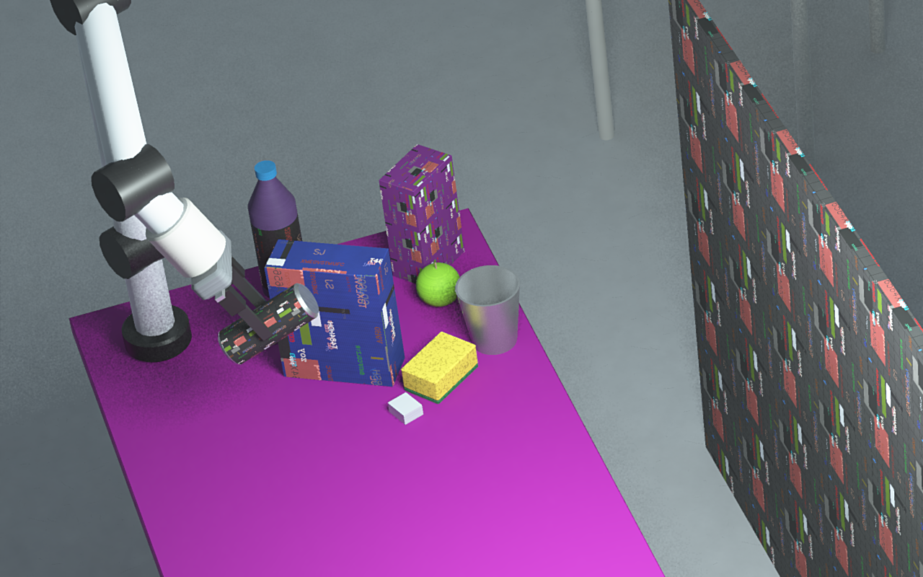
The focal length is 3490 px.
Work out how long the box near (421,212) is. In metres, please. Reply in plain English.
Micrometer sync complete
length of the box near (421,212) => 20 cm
Along its longest axis, the box near (421,212) measures 0.2 meters.
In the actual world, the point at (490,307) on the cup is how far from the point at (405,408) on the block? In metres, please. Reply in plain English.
Straight-line distance, the point at (490,307) on the cup to the point at (405,408) on the block: 0.22 meters.
